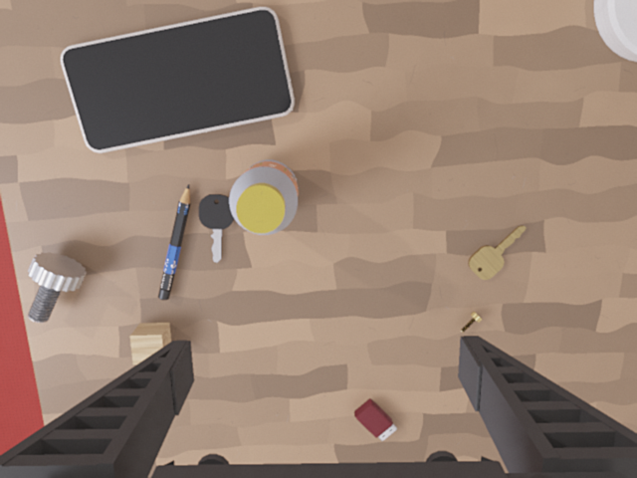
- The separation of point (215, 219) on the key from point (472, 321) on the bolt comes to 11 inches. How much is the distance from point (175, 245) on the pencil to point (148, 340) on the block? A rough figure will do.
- around 4 inches
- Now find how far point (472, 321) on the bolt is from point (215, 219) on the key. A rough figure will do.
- 11 inches
